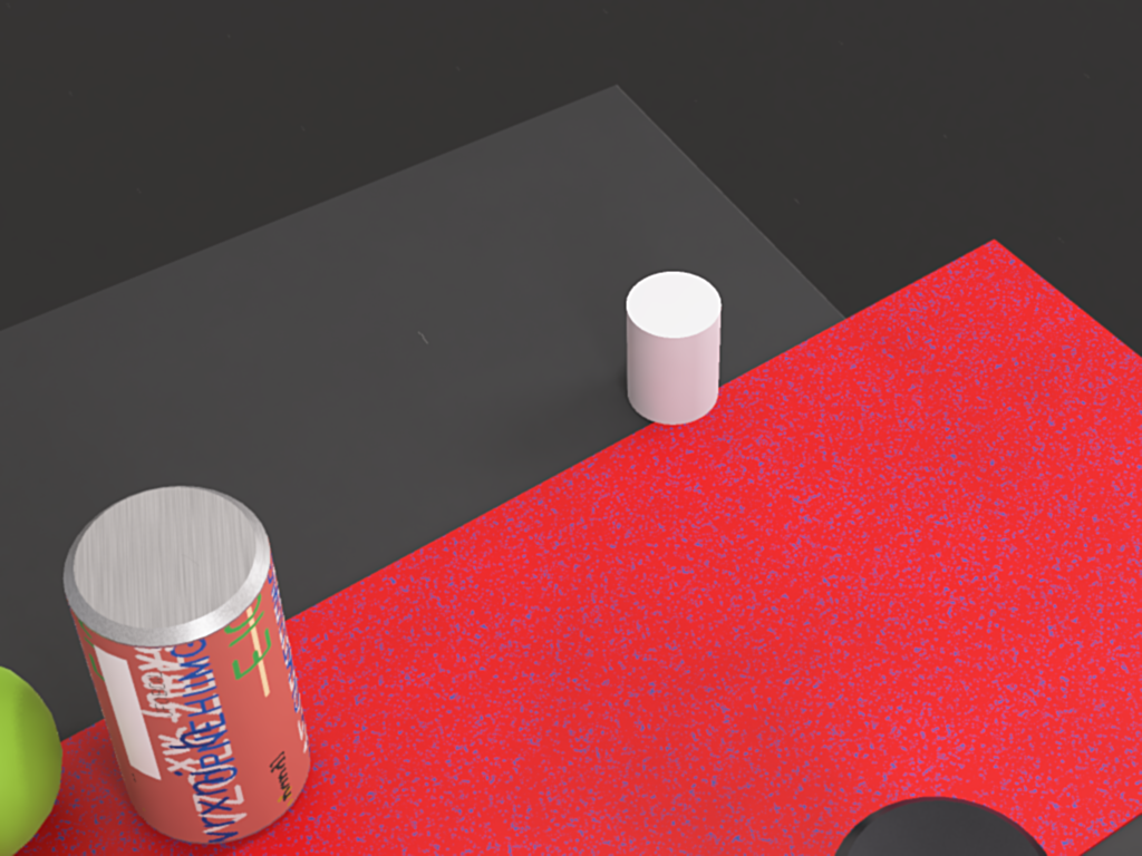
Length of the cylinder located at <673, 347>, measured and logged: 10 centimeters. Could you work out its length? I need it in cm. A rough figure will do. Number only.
10
